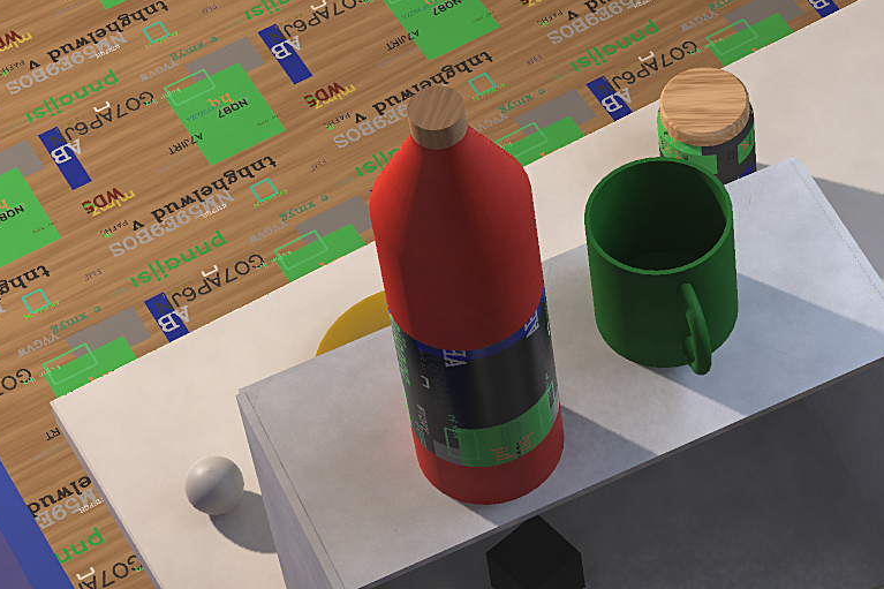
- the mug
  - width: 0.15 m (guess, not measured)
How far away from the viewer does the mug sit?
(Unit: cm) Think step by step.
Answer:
Real size ≈ 8.5 cm
Endpoints: (590, 271), (734, 262)
Size in pixels = sqrt((734 - 590)^2 + (271 - 262)^2) = 144 px
Focal length ≈ 3370 px
Depth = focal length * real size / size in pixels = 3370 * 8.5 / 144 = 198.9 cm
